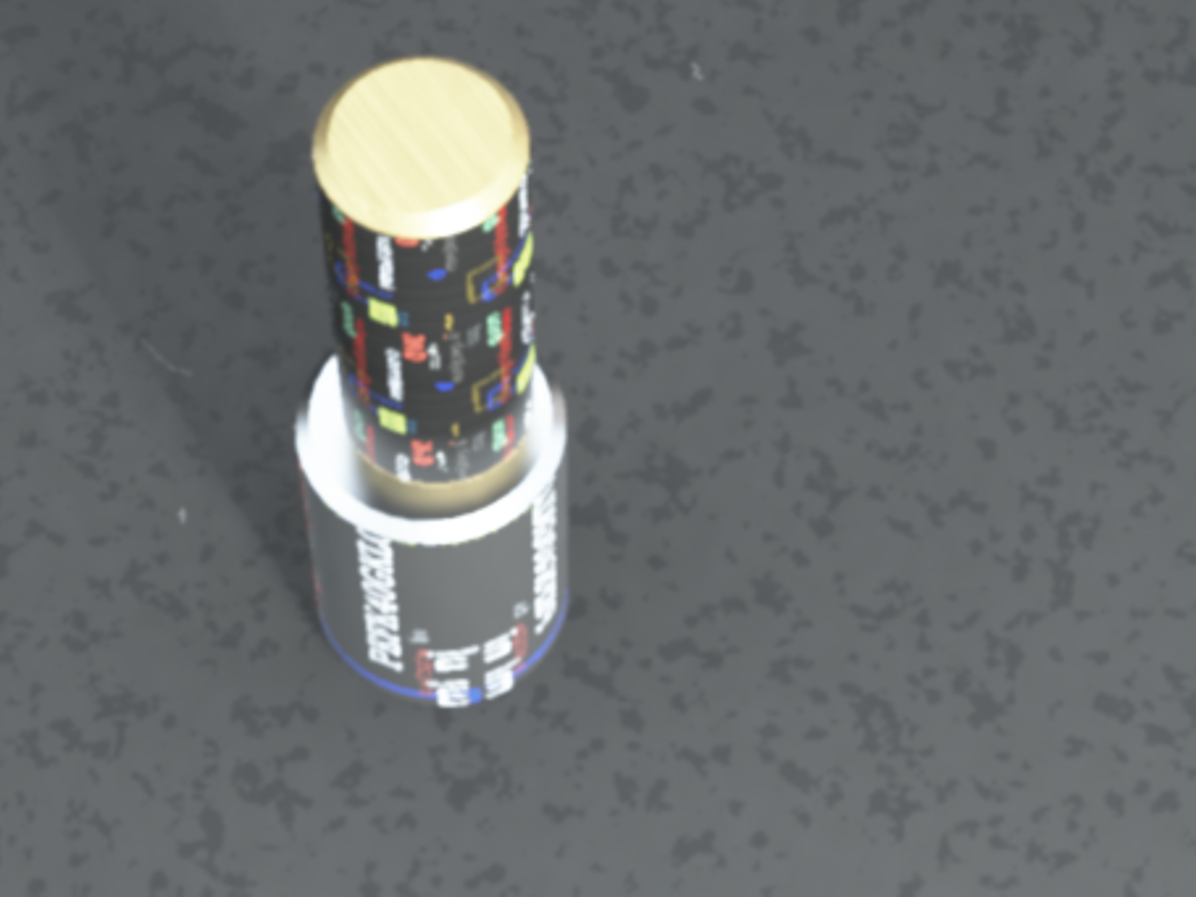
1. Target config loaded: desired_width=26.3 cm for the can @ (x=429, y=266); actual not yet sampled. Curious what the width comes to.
5.1 cm
